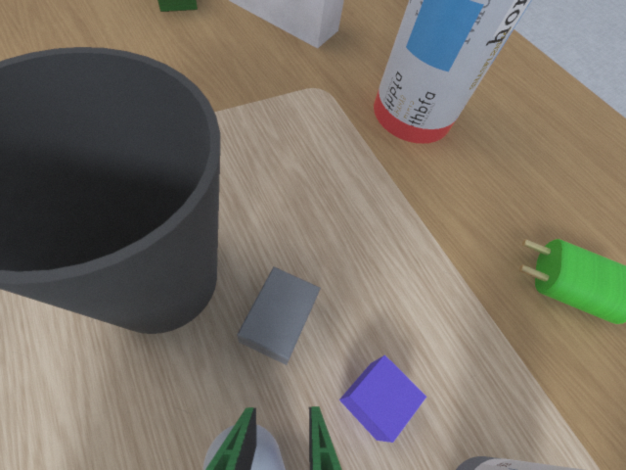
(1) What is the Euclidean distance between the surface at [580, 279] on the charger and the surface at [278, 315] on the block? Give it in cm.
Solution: About 17 cm.
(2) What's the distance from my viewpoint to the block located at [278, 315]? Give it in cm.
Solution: About 17.3 cm.
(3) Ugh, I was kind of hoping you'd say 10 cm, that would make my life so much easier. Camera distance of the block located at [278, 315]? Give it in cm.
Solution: About 17.3 cm.
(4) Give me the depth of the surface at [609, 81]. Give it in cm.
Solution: About 154.7 cm.
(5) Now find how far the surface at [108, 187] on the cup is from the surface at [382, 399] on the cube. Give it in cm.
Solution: About 15.7 cm.
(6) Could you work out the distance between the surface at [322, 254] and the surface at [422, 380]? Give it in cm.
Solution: About 8.7 cm.
